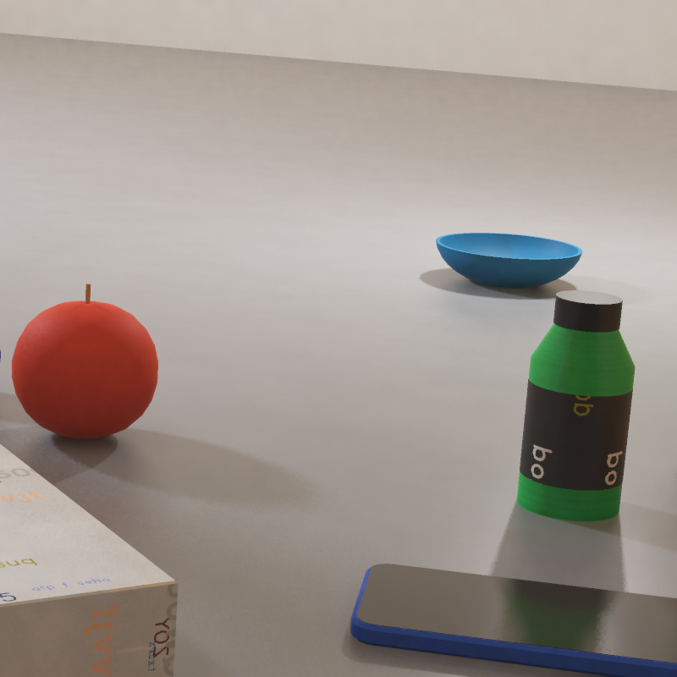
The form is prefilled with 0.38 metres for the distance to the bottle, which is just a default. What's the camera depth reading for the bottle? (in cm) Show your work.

Physical size ≈ 10.6 cm
Endpoints: (566, 520), (590, 291)
Size in pixels = √((590 - 566)² + (520 - 291)²) = 230 px
Focal length ≈ 1760 px
Distance = focal length · physical size / size in pixels = 1760 · 10.6 / 230 = 81.1 cm
